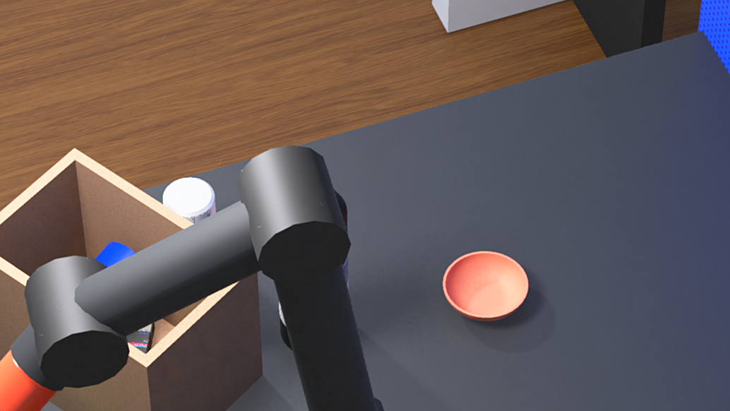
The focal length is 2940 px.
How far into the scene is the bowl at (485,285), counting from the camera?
3.8 m
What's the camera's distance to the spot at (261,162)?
3.05 m
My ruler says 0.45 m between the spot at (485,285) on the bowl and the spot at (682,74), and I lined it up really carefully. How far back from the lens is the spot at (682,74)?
3.88 m
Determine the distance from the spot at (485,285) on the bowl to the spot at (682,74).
0.45 m
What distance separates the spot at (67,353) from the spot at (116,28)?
2.22 m
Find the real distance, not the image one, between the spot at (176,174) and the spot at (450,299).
1.45 m
